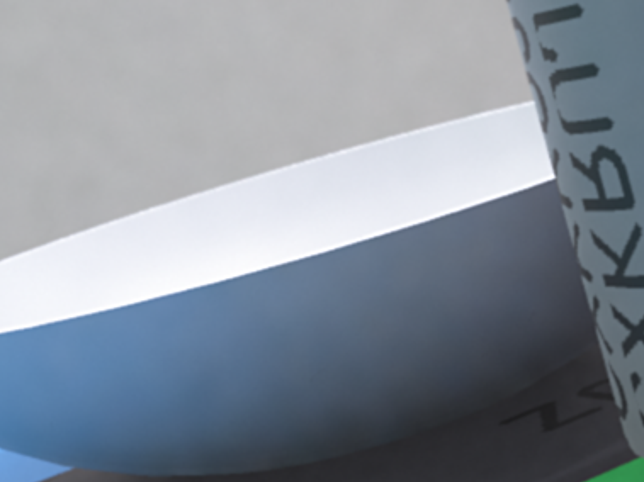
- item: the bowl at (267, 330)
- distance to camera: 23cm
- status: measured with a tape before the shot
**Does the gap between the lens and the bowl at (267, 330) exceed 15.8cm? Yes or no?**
Yes.

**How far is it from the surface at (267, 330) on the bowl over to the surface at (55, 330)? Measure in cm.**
About 2.8cm.

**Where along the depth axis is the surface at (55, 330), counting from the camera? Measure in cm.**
About 23.4cm.

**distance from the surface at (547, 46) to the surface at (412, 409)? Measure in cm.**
About 7.5cm.

